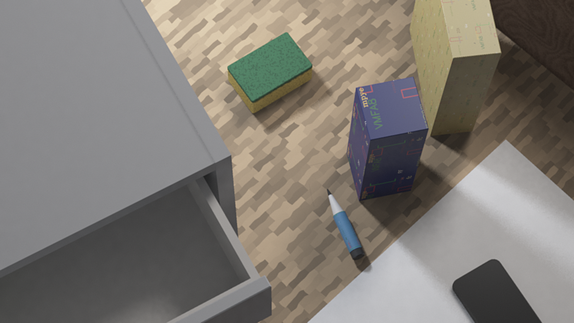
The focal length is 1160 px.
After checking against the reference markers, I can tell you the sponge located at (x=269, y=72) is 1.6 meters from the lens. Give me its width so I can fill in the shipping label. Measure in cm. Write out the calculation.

Distance = 160.0 cm (your figure)
Edges: (256, 49), (284, 95)
Size in the image = √((284 − 256)² + (95 − 49)²) = 54 px
Actual size = distance × size in the image / focal length = 160.0 × 54 / 1160 = 7.4 cm
